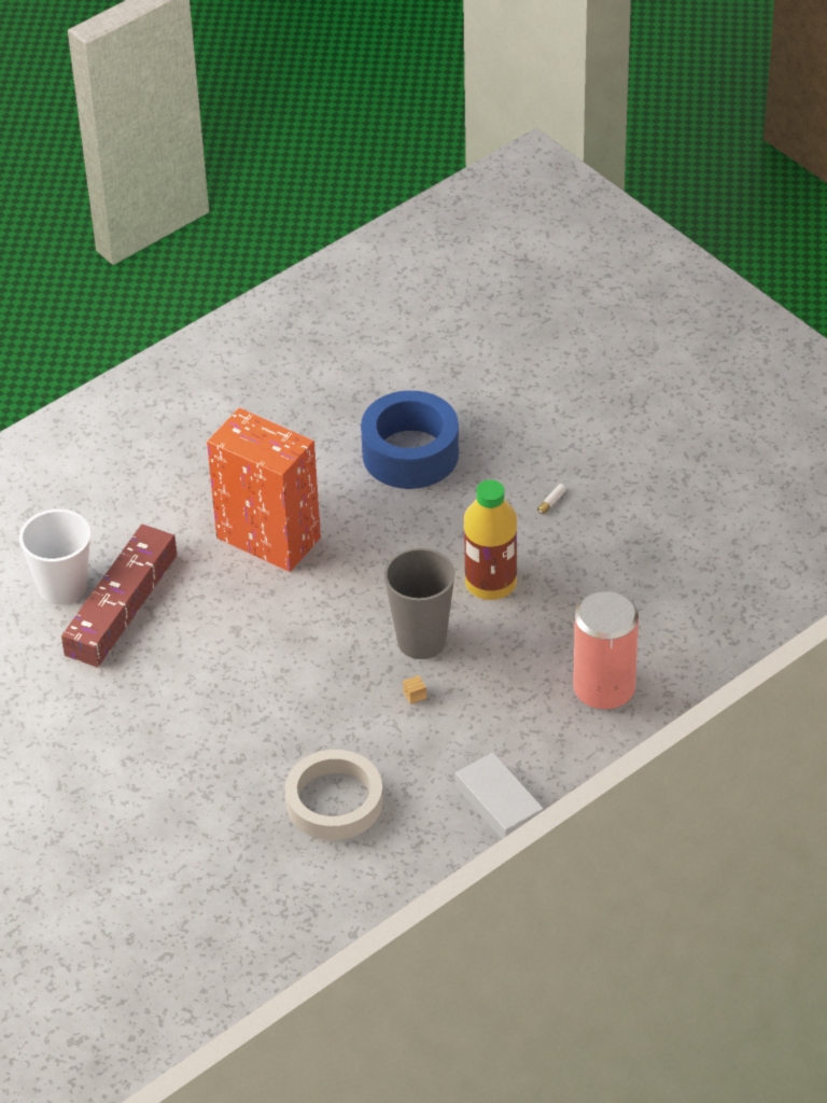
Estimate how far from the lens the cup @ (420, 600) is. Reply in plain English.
In camera coordinates, the cup @ (420, 600) has a depth of 10.8 ft.

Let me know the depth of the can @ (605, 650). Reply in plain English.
Relative to the camera, the can @ (605, 650) sits at a depth of 10.7 ft.

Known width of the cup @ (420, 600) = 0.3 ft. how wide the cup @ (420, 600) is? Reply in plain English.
The cup @ (420, 600) measures 0.3 ft across.

